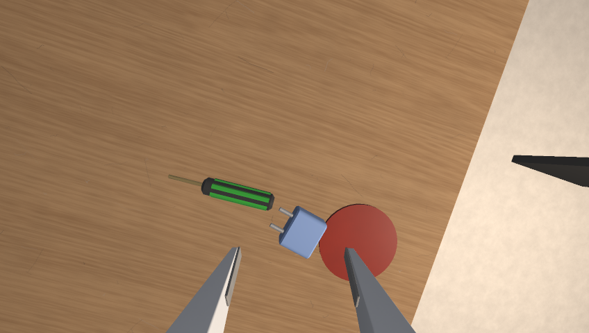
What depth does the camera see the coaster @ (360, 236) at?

0.261 metres

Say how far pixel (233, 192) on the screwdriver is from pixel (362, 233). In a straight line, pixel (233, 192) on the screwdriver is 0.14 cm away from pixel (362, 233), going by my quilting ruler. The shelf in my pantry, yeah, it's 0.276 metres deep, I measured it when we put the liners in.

About 0.145 metres, going by the photo. Is 0.14 cm a typo?

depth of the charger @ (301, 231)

0.236 metres

